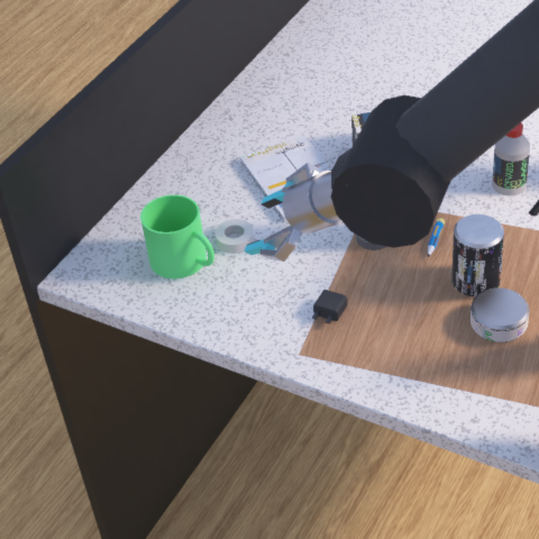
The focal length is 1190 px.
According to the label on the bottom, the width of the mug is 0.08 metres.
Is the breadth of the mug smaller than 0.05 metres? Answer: No
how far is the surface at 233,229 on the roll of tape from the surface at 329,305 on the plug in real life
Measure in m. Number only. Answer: 0.22
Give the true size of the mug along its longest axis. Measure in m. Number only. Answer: 0.12
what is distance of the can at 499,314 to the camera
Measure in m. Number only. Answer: 1.57
